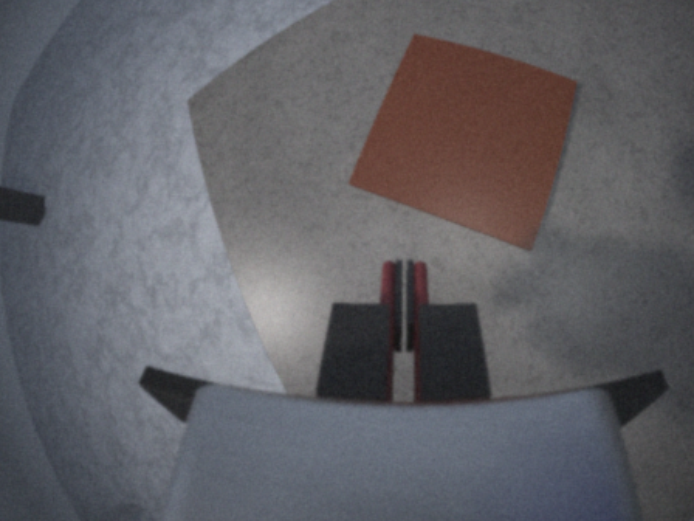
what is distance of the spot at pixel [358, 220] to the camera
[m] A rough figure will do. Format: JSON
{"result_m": 0.19}

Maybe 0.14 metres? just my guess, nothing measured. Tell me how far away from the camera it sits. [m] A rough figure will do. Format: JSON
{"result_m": 0.19}

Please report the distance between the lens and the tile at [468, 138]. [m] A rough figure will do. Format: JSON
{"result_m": 0.16}

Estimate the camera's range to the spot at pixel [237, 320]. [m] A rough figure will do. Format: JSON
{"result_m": 1.22}

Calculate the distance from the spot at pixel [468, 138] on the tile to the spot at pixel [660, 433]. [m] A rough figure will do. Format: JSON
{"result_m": 0.23}

